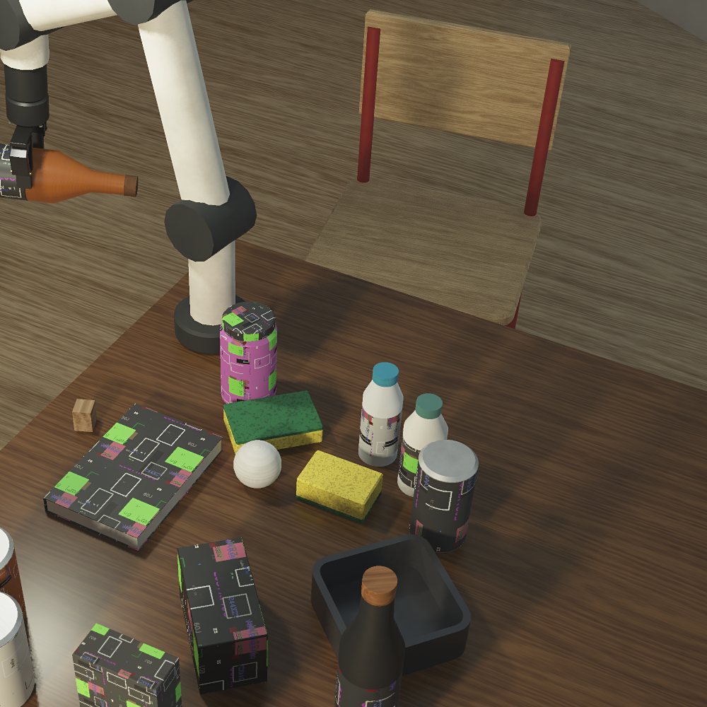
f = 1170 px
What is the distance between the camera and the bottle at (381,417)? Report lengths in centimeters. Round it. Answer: 138
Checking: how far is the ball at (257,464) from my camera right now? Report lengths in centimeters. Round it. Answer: 136
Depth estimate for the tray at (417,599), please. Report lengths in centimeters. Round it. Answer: 128
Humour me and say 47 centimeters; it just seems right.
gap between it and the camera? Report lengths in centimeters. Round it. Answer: 128
